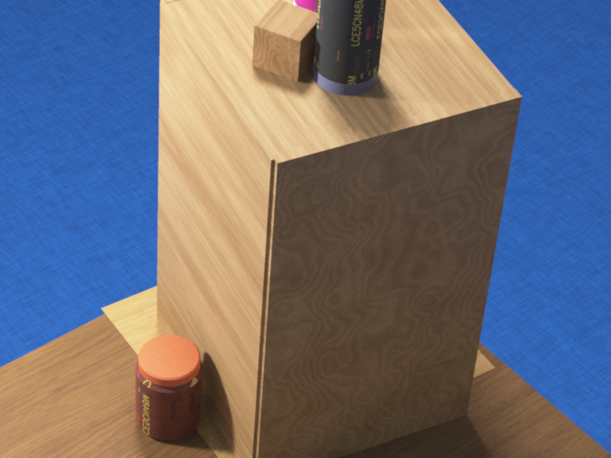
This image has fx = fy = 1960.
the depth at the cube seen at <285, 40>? 2 meters
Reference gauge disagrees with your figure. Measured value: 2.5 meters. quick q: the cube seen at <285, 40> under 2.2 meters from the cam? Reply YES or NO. NO
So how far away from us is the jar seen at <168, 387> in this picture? 2.8 meters
